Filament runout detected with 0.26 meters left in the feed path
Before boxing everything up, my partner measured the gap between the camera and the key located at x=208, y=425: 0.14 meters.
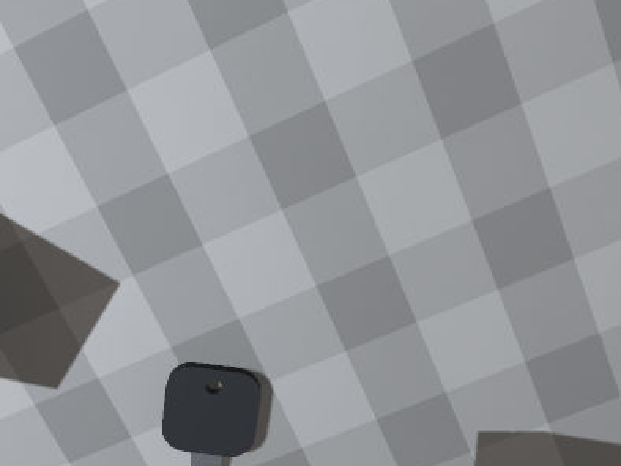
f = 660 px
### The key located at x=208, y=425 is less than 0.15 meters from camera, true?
yep

